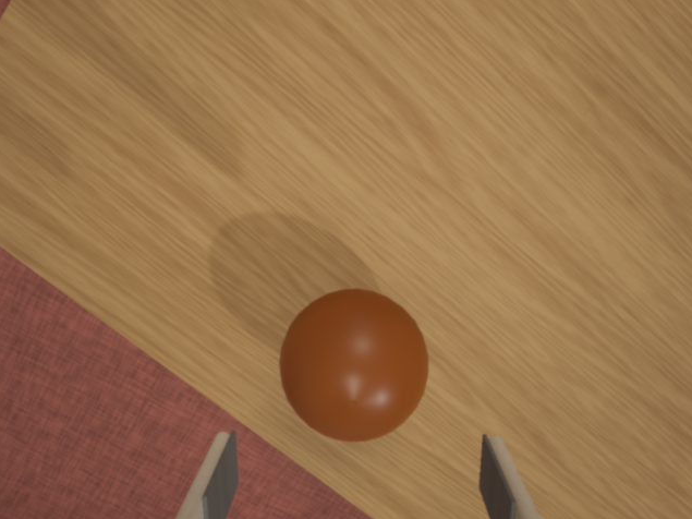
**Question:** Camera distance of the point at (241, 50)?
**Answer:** approximately 21.3 cm

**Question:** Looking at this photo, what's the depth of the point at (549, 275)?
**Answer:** approximately 23.7 cm

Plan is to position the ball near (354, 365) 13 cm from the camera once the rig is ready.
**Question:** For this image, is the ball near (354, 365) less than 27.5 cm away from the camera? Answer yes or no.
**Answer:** yes

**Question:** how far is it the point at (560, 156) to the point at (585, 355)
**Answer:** approximately 10.4 cm

